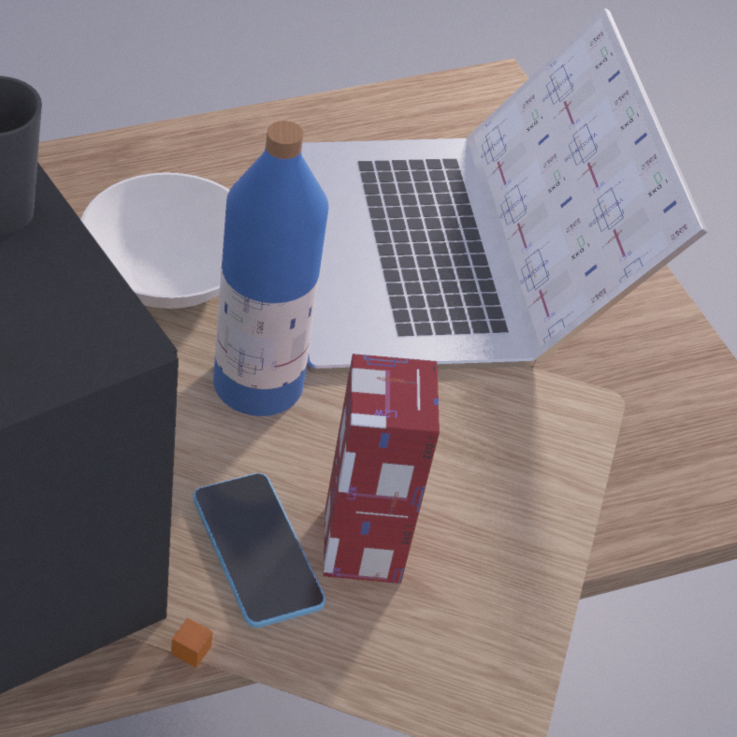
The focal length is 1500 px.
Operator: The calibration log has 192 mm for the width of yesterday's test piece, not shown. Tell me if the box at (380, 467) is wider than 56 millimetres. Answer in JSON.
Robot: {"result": true}
